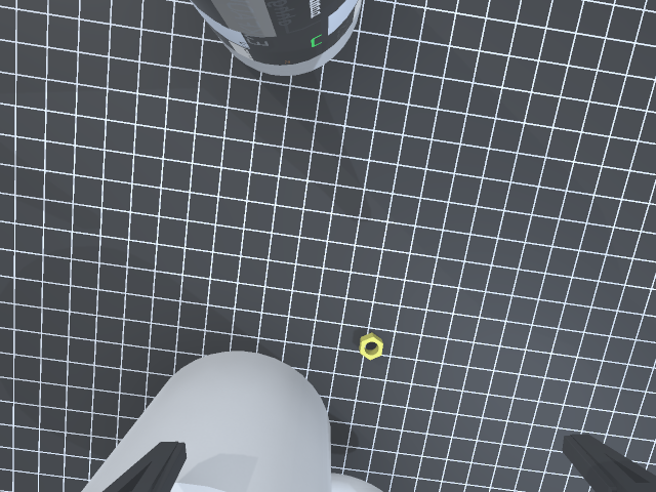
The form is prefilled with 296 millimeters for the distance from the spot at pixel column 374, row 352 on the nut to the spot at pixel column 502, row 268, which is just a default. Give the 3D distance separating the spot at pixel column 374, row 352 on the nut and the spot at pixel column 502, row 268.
around 68 millimeters
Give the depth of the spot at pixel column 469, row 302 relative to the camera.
around 171 millimeters
